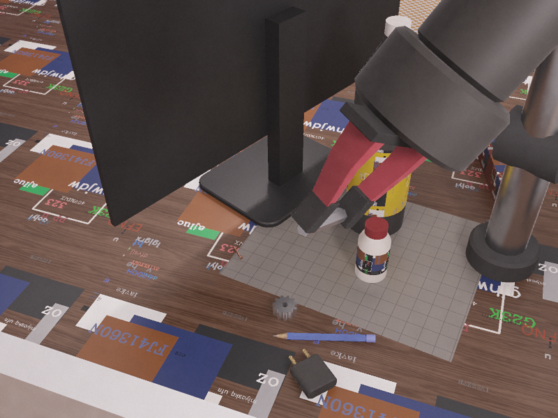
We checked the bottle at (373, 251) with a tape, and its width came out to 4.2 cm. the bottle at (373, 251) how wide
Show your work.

Real size ≈ 4.2 cm (as stated)
No estimate is needed, so the answer is 4.2 cm.
